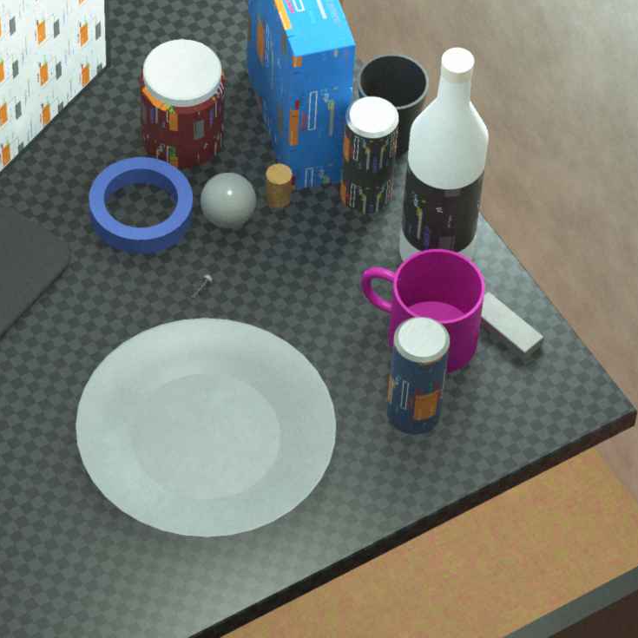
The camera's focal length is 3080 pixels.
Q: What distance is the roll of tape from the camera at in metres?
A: It's roughly 3.13 m from the lens.
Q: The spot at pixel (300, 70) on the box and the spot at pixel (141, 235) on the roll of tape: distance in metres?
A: Around 0.24 m.
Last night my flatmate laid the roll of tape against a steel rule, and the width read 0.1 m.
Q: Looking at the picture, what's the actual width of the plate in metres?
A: 0.24 m wide.
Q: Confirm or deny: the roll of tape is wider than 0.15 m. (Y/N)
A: N
